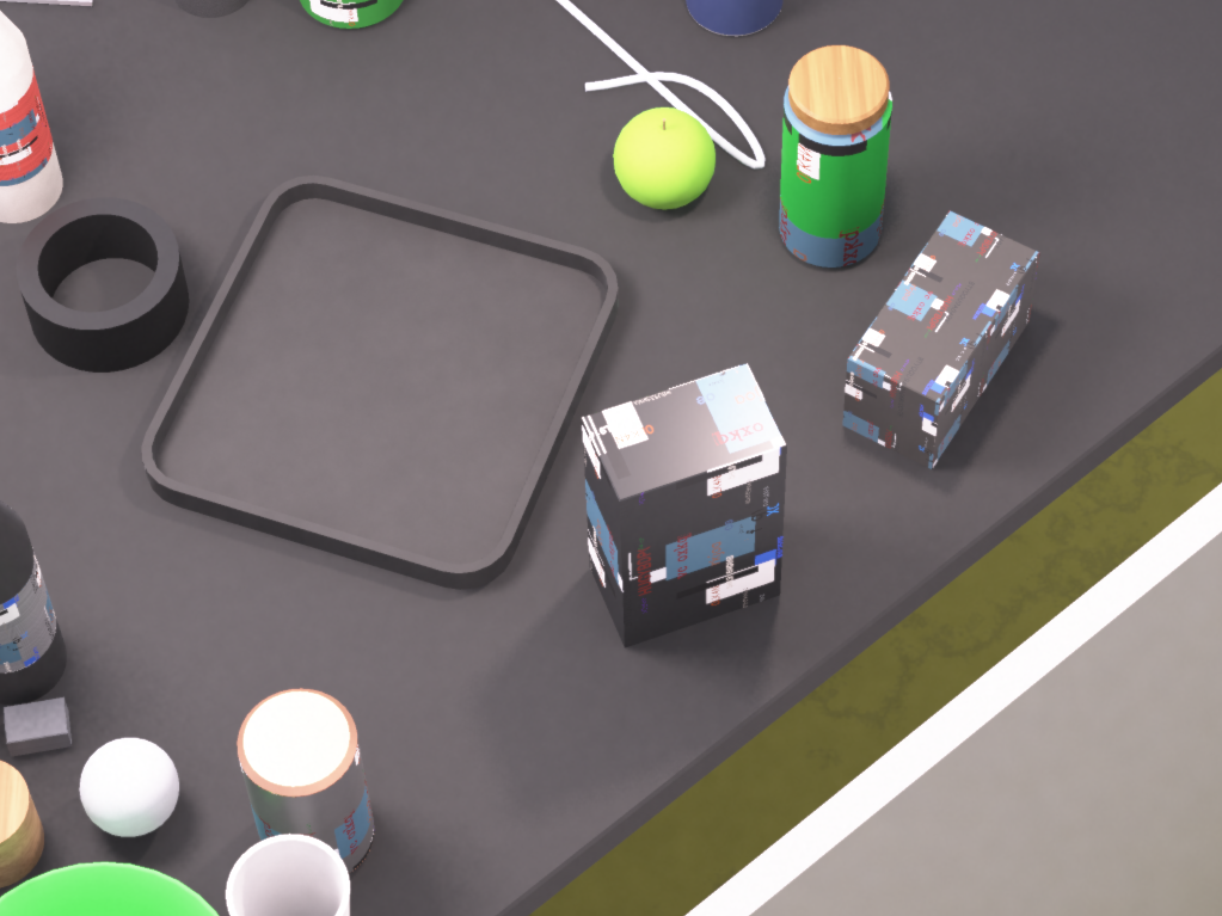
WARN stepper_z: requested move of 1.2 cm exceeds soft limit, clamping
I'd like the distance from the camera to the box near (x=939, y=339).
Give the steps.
Actual span ≈ 15.0 cm
Endpoints: (872, 440), (1006, 236)
Span in pixels = √((1006 - 872)² + (440 - 236)²) = 244 px
Focal length ≈ 3240 px
Distance = focal length · actual span / span in pixels = 3240 · 15.0 / 244 = 199.2 cm
